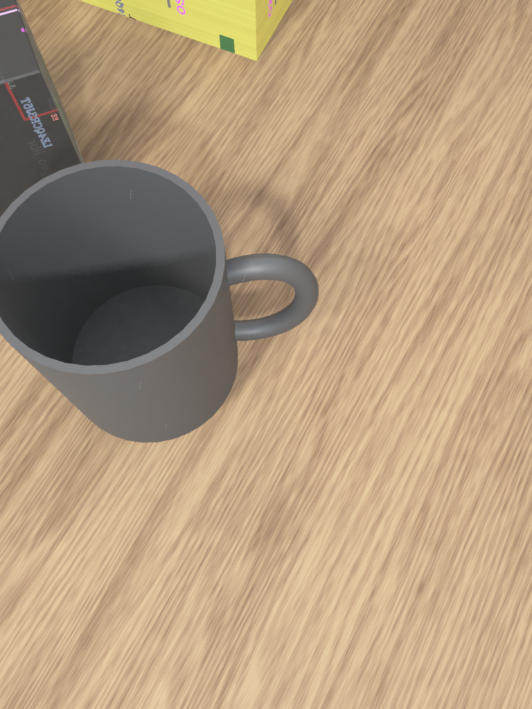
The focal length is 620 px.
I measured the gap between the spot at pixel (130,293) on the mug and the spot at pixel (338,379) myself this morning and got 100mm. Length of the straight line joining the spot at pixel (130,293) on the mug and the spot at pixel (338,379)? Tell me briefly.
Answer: From what you told me, 100mm.
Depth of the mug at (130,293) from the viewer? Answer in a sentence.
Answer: The depth is 276mm.
